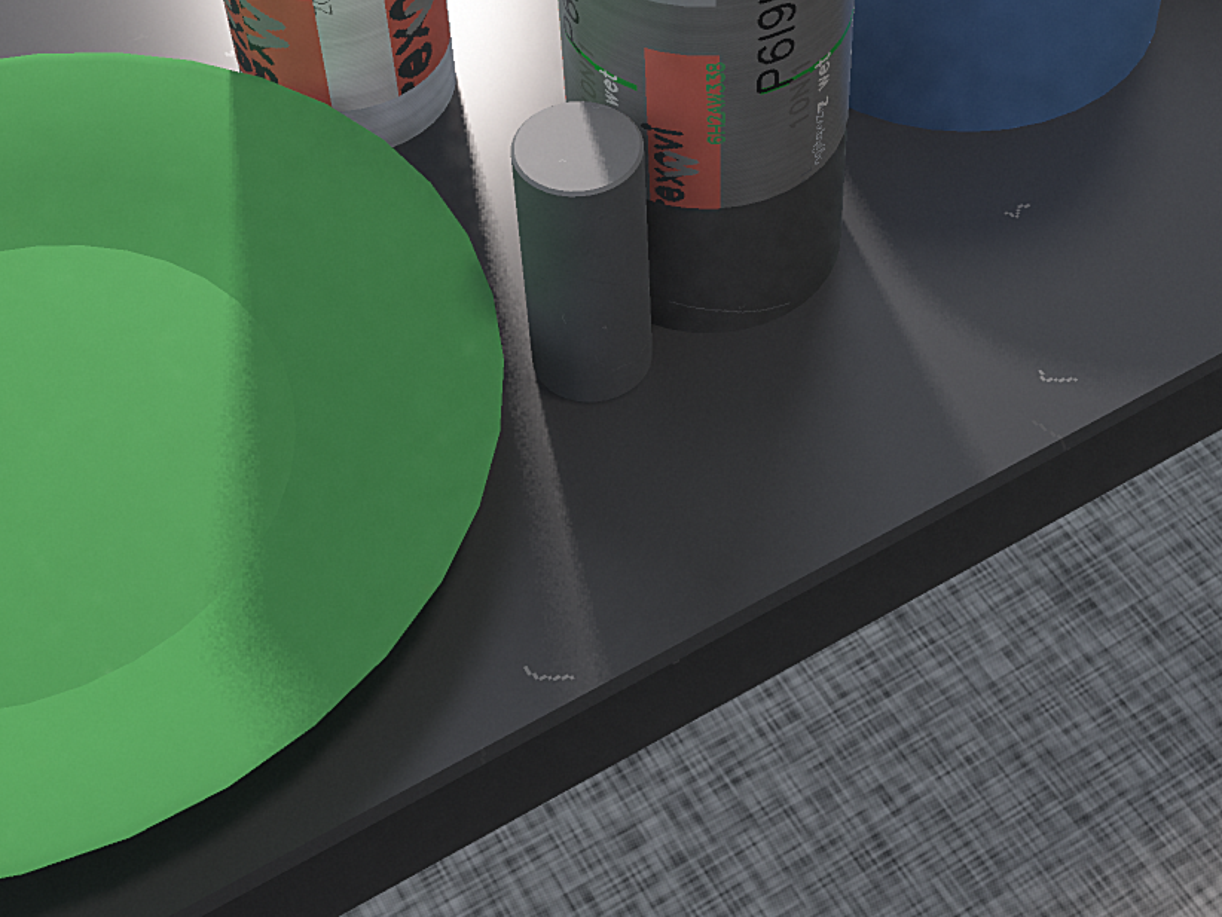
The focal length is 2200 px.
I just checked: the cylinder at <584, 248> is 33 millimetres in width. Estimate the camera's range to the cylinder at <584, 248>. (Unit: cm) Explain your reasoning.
Real size: about 3.3 cm, as given
Opposite edges: (523, 257), (647, 245)
Size in pixels = sqrt((647 - 523)^2 + (257 - 245)^2) = 125 px
Depth = focal length * real size / size in pixels = 2200 * 3.3 / 125 = 58.1 cm
